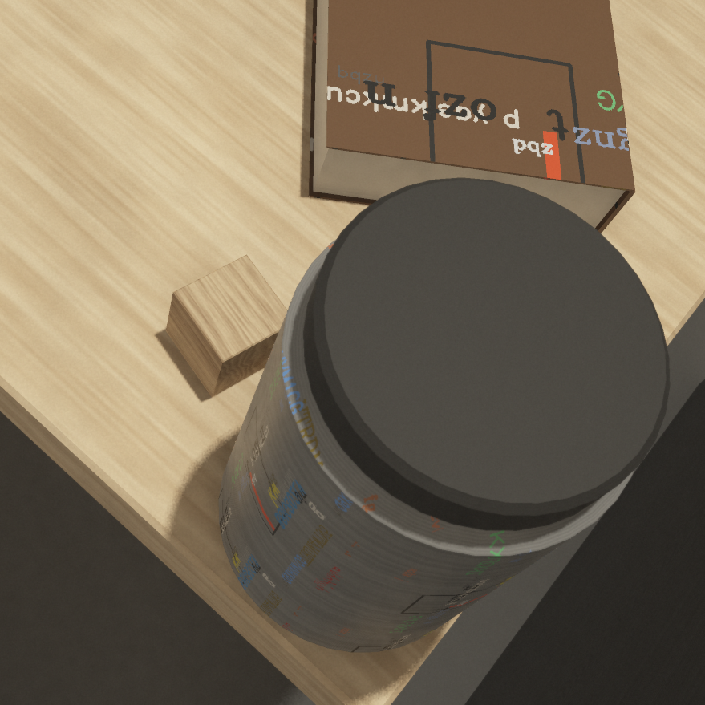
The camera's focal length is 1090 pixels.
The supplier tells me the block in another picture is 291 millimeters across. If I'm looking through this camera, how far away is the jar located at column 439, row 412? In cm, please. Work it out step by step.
True size: about 8.2 cm
Endpoints: (295, 291), (559, 545)
Size in pixels = sqrt((559 - 295)^2 + (545 - 291)^2) = 366 px
Distance from the camera = focal length * true size / size in pixels = 1090 * 8.2 / 366 = 24.4 cm
